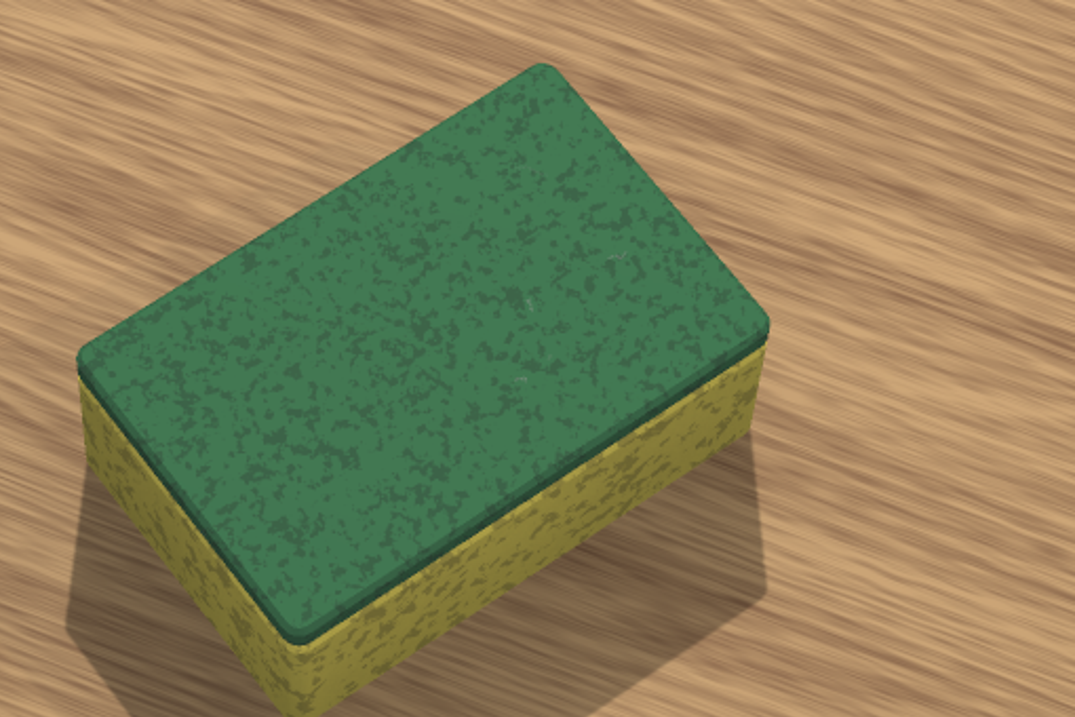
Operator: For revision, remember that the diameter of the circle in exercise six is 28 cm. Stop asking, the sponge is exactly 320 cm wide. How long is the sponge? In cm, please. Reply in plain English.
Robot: Approximately 10.8 cm.
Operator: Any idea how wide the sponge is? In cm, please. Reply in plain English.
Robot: I think there's been a mix-up: it looks like 7.5 cm, not 320 cm.
